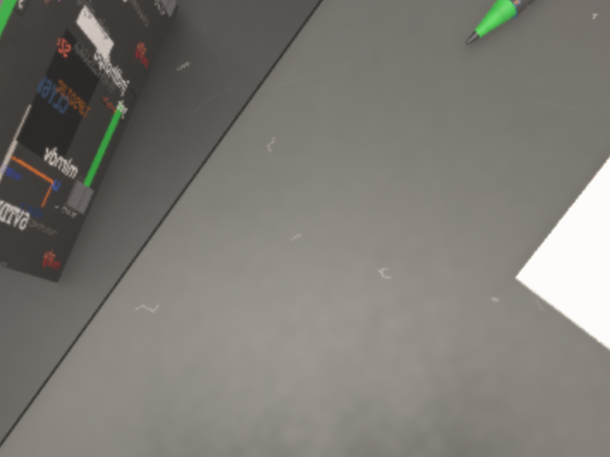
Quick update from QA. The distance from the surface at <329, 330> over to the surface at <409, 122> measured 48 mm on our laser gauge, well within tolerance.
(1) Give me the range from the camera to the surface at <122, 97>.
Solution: 153 mm.
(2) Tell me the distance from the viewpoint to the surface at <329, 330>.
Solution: 150 mm.
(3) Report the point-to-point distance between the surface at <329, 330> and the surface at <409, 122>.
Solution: 48 mm.
